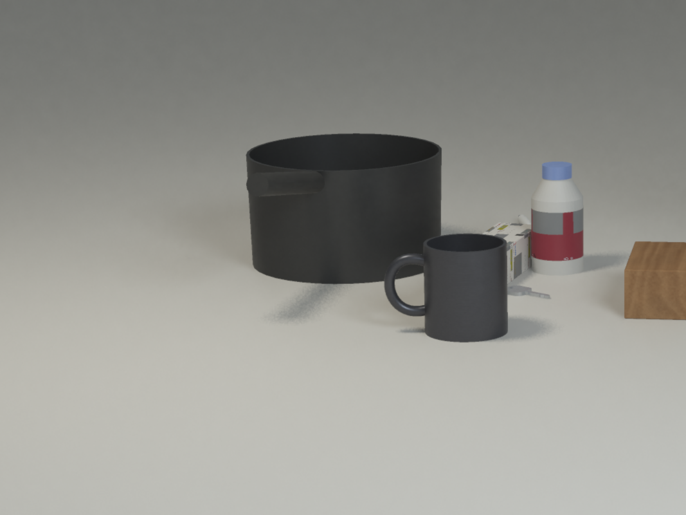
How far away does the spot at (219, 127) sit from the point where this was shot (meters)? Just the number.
3.4
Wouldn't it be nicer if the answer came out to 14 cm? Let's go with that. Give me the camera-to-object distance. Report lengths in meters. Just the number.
3.4
